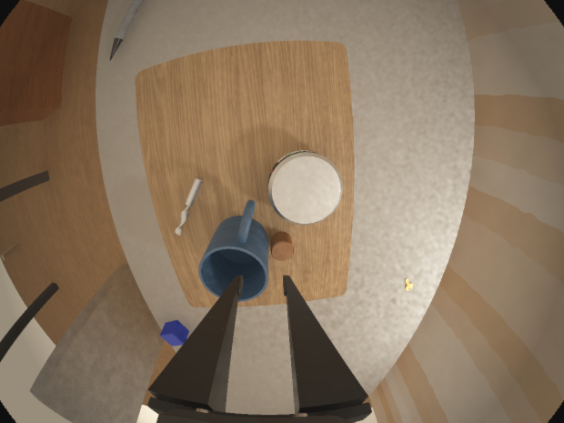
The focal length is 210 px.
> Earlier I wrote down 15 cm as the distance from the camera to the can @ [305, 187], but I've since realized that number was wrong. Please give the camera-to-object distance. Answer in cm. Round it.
23 cm
